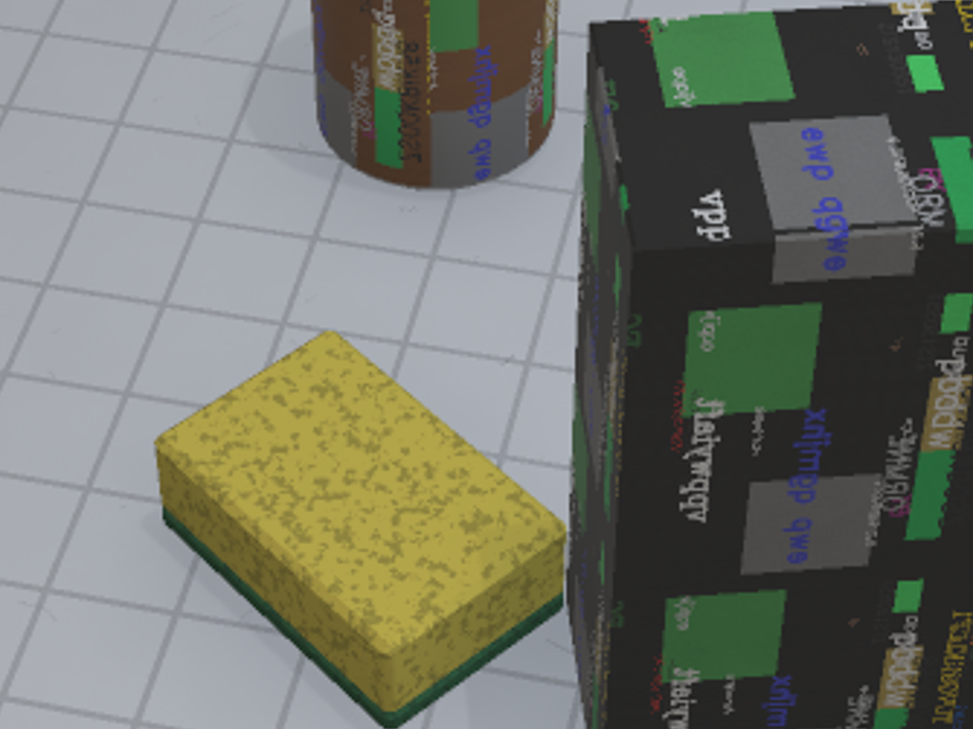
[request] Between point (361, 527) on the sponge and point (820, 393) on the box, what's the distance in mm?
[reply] Around 150 mm, point to point.
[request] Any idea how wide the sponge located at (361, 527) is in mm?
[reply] Something like 61 mm.
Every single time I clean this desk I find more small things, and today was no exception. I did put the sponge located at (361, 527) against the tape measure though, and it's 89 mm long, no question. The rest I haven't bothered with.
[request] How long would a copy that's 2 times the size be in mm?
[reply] Going by the figure you gave, it's 178 mm.
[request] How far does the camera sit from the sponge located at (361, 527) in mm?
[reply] It's 661 mm away.
